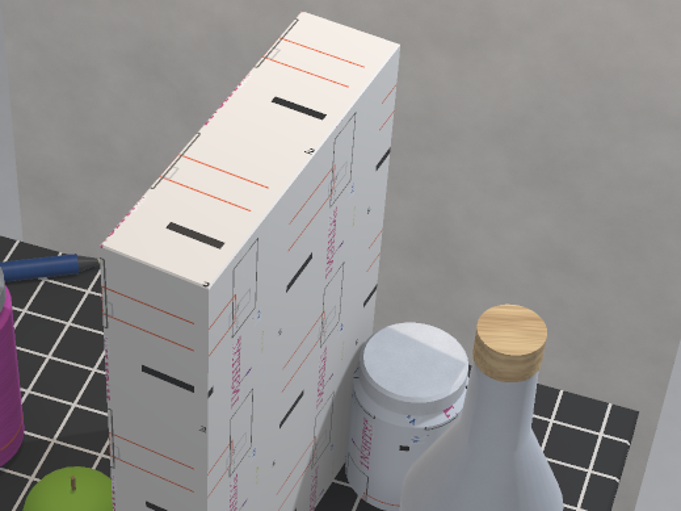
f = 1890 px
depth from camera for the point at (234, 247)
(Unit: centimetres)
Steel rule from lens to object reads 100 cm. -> 100
